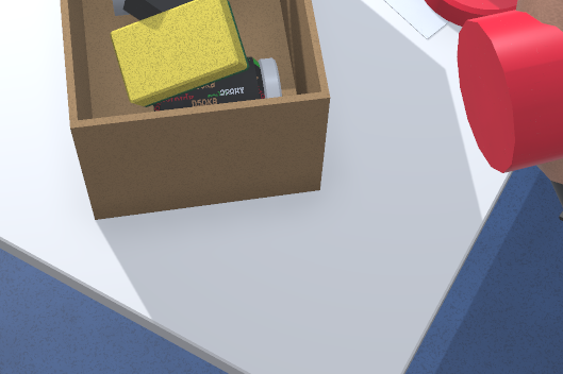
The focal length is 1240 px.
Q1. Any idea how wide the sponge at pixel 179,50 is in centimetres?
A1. 6.9 cm

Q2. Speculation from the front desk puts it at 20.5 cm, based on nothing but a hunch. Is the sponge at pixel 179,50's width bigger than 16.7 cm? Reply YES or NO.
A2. NO

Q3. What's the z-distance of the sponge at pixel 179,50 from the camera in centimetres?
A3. 102.6 cm

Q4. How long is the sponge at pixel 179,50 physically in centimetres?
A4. 10.4 cm

